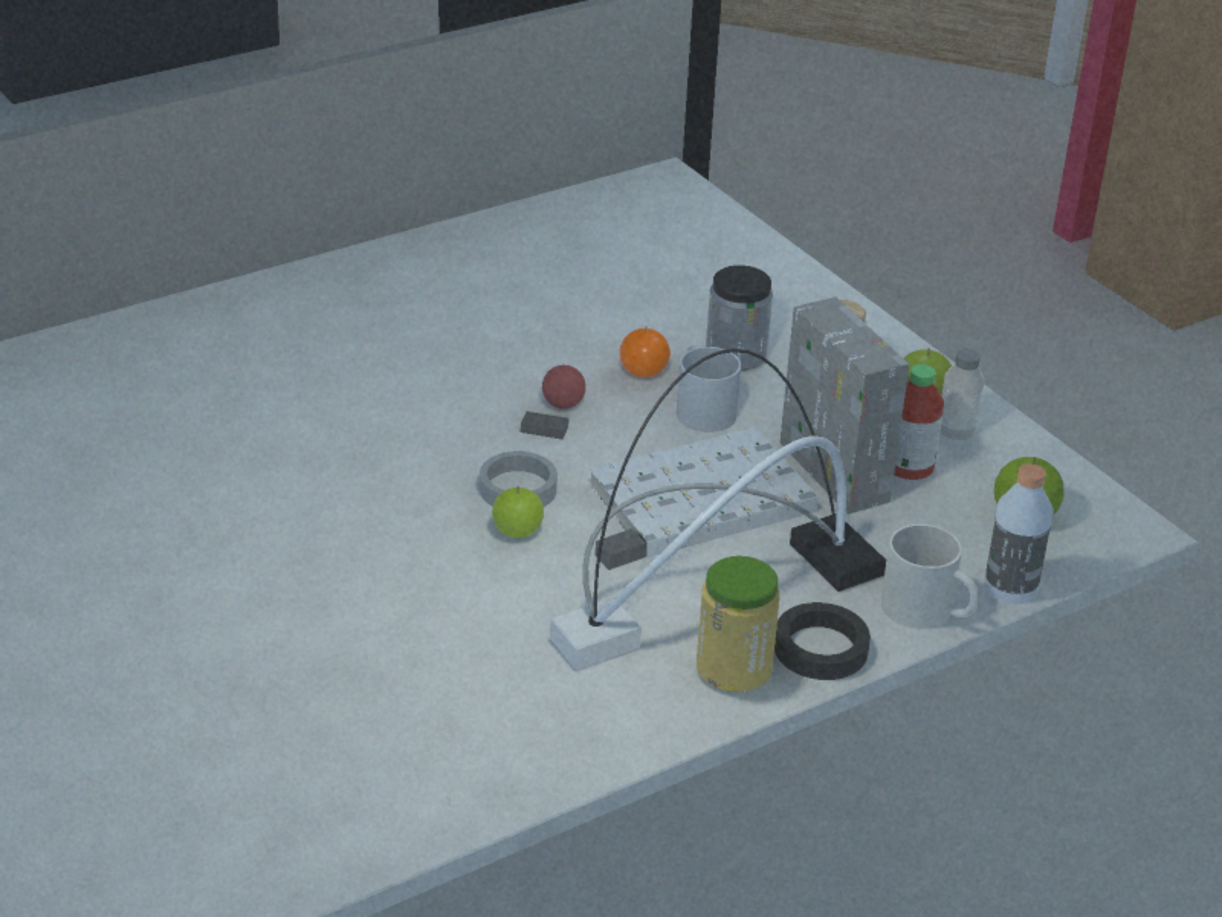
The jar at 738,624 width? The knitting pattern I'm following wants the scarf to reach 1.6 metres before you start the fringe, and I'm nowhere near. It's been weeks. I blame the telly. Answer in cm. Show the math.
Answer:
Depth: about 236.2 cm
Endpoints: (701, 621), (775, 627)
Apparent size = sqrt((775 - 701)^2 + (627 - 621)^2) = 74 px
Focal length: about 2200 px
Real size = depth * apparent size / focal length = 236.2 * 74 / 2200 = 7.9 cm
